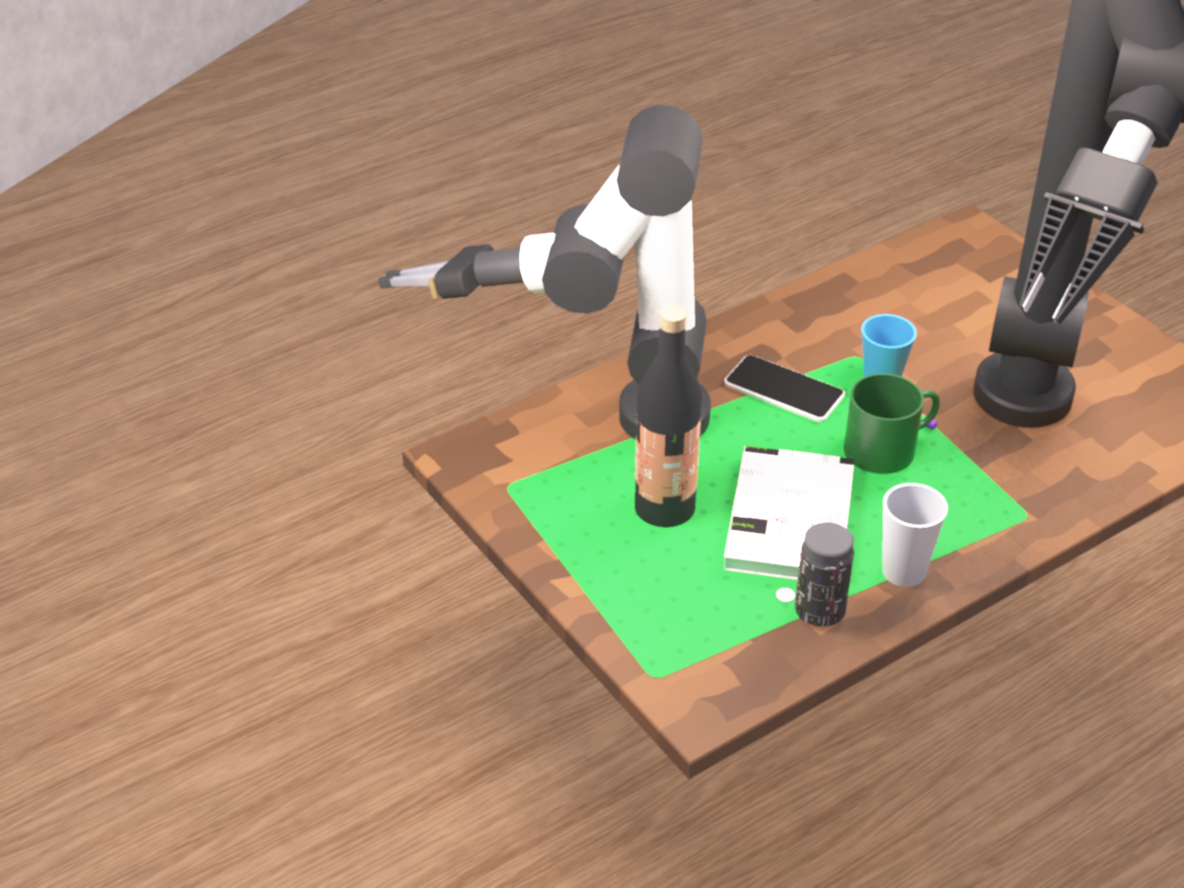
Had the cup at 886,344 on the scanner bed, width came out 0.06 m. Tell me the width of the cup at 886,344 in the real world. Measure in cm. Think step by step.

Actual size = 6.0 cm (as stated)
Answer: 6.0 cm
